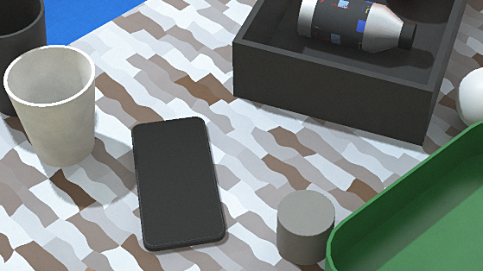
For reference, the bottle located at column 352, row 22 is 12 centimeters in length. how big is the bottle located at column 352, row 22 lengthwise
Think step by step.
Physical span = 12.0 cm (your figure)
Answer: 12.0 cm
